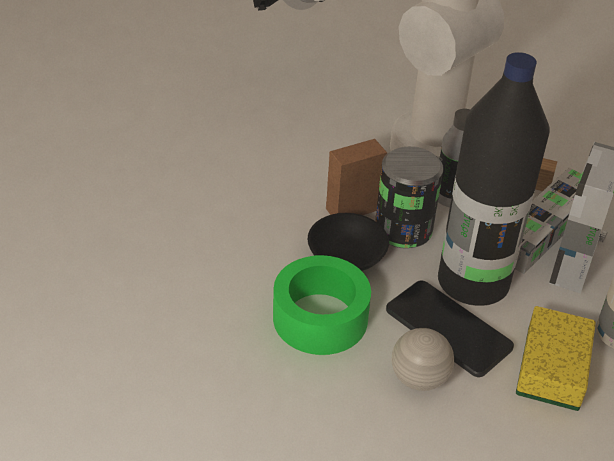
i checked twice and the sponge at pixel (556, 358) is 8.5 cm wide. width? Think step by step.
Physical span ~ 8.5 cm, as given
There's nothing to calculate: the width is 8.5 cm.
